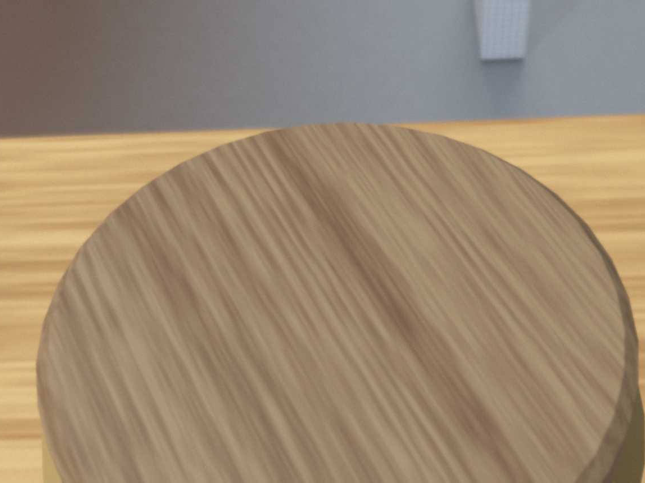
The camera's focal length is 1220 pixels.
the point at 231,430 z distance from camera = 14.8 cm.
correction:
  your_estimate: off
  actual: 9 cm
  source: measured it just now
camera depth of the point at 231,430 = 9 cm.
